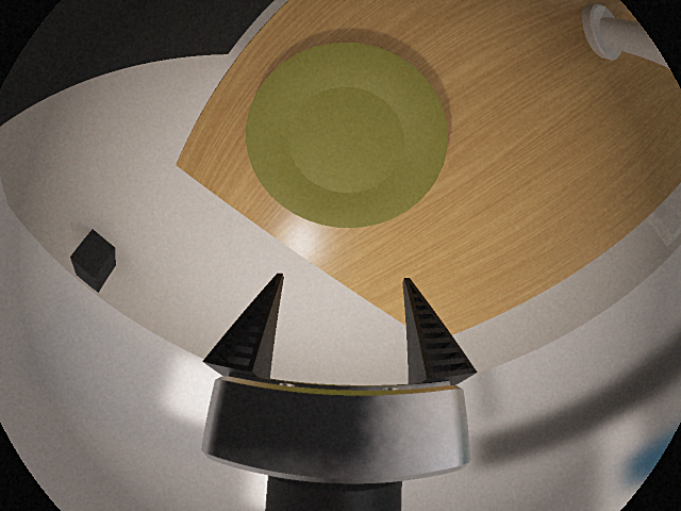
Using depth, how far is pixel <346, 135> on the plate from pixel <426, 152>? 0.1 m.
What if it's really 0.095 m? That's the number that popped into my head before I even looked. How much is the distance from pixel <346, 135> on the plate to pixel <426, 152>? 0.1 m.
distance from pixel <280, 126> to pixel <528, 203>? 0.398 m.
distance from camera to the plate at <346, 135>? 0.26 m.
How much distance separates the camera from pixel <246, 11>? 0.442 m.
